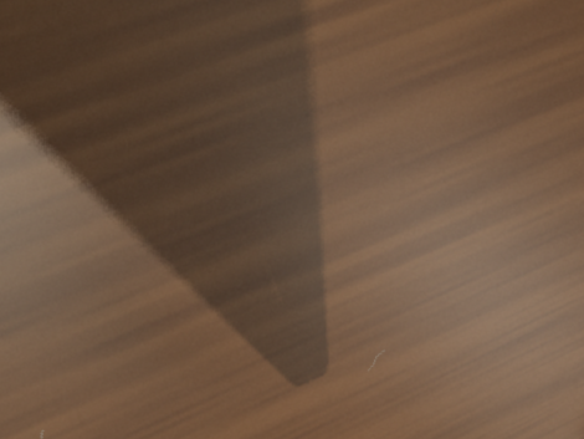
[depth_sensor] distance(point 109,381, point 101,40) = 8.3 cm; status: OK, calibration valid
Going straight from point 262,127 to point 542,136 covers 8 cm.
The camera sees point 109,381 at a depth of 16.9 cm.
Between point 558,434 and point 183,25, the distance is 21.9 cm.
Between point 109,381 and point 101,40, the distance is 8.3 cm.
